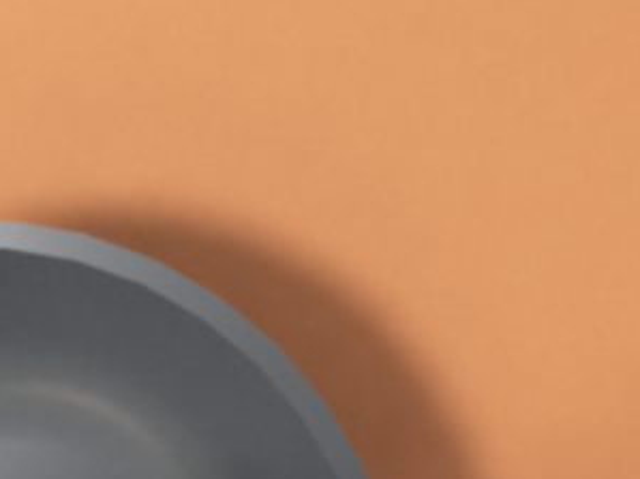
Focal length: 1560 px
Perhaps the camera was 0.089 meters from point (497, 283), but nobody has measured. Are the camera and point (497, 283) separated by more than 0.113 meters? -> Yes.
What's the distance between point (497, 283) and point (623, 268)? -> From point (497, 283) to point (623, 268) it is 0.016 meters.
